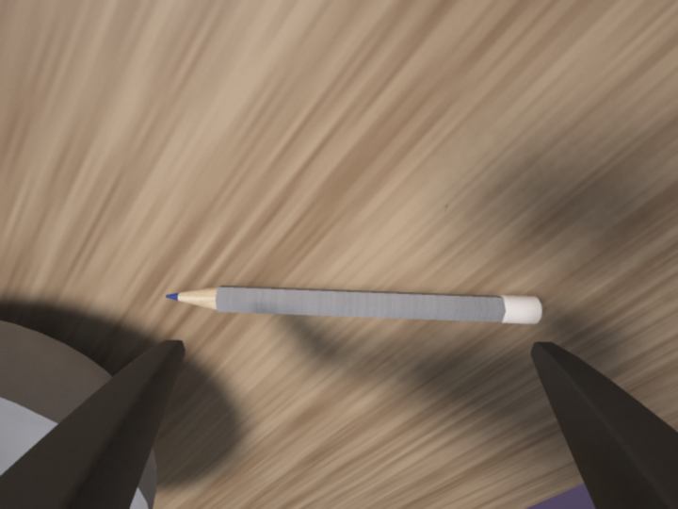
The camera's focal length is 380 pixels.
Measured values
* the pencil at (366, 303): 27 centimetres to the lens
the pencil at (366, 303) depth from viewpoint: 27 centimetres
